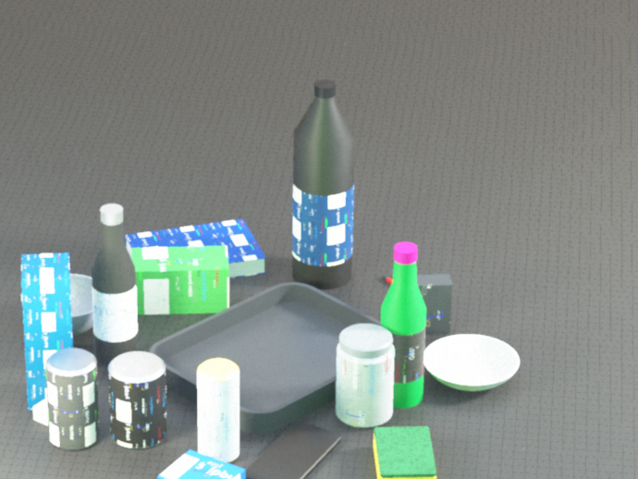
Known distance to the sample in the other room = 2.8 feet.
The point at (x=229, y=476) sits 10.3 feet from the camera.
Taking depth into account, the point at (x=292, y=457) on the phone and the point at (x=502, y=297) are 1.7 feet apart.
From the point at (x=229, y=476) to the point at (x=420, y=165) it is 3.2 feet.
